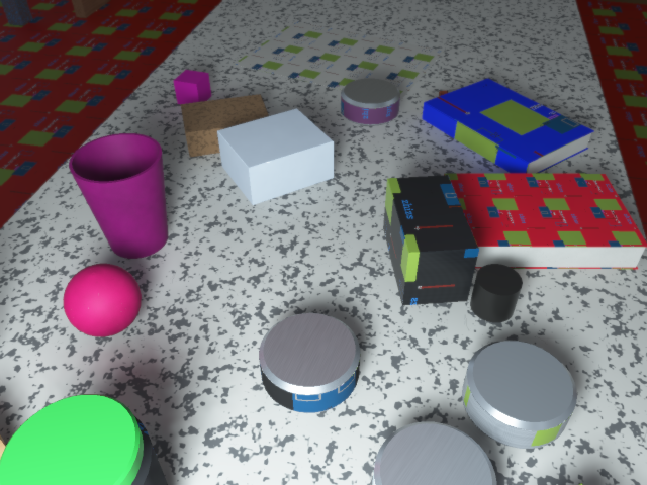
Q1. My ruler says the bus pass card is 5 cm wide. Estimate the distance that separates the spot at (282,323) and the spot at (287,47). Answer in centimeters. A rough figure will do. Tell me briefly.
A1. I get 66 cm.

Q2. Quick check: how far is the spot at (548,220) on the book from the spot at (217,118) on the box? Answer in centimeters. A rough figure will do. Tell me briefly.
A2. I get 43 cm.

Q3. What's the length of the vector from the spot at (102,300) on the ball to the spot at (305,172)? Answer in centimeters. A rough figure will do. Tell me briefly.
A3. Approximately 29 cm.

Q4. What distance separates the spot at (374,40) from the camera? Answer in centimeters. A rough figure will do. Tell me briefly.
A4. The depth is 104 cm.

